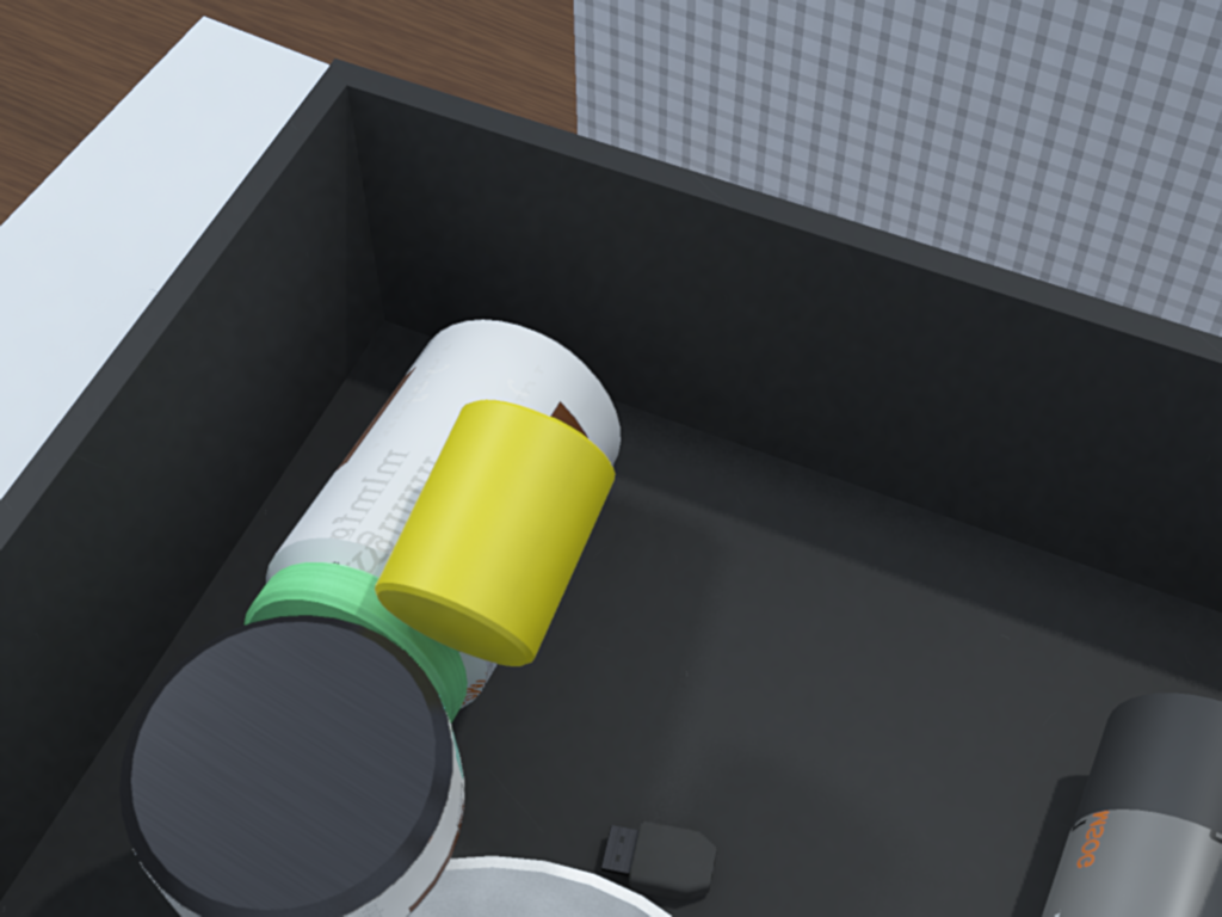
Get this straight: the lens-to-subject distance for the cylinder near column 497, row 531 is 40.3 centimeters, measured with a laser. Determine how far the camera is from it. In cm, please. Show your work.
Distance from the camera = 40.3 cm (from the question)
Answer: 40.3 cm
